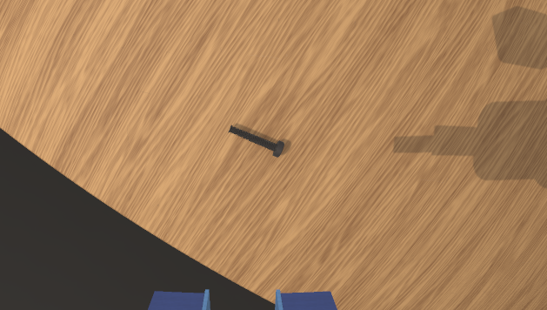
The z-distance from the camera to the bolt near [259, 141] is 10 inches.
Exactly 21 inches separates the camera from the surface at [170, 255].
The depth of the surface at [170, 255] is 21 inches.
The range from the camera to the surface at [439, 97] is 11 inches.
